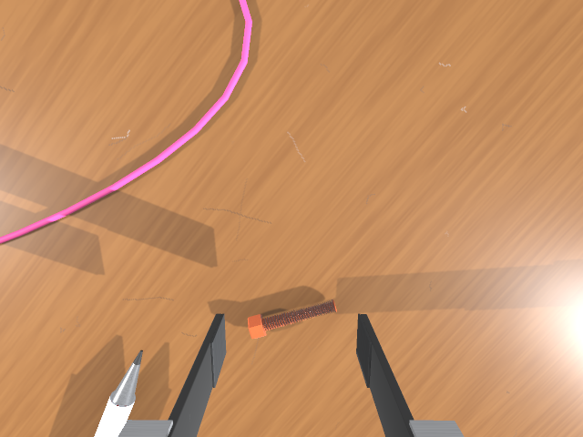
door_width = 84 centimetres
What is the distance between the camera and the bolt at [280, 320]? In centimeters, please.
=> Roughly 19.4 centimetres.
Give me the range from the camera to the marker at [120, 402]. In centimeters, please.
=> Roughly 19.4 centimetres.
